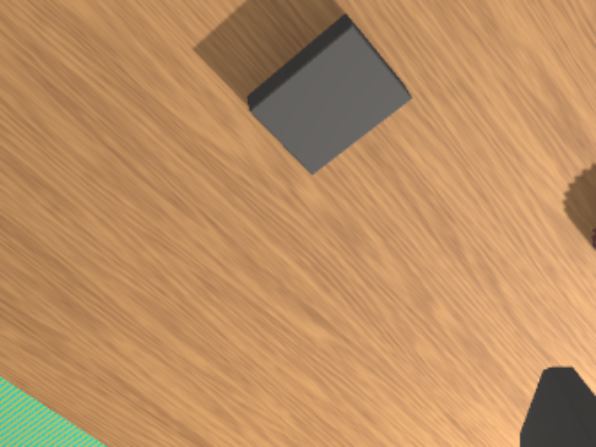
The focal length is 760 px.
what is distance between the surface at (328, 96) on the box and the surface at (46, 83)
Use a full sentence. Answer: In the real scene, the surface at (328, 96) on the box and the surface at (46, 83) are separated by 14.9 centimetres, point to point.
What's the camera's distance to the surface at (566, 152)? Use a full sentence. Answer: The camera sees the surface at (566, 152) at a depth of 45.7 centimetres.
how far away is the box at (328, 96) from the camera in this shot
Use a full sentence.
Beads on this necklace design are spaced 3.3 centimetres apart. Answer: Relative to the camera, the box at (328, 96) sits at a depth of 39.7 centimetres.
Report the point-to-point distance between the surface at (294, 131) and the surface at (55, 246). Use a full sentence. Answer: Taking depth into account, the surface at (294, 131) and the surface at (55, 246) are 16.4 centimetres apart.
